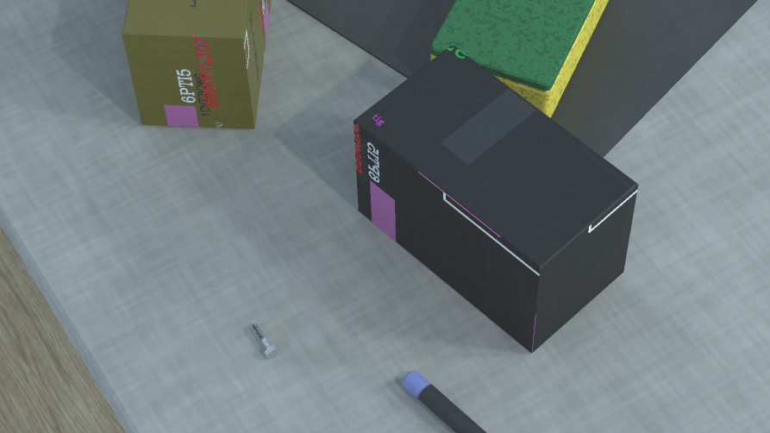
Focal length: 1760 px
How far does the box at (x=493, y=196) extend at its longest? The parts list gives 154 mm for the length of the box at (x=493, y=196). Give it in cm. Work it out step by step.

Physical size ≈ 15.4 cm (from the question)
So the length is 15.4 cm.
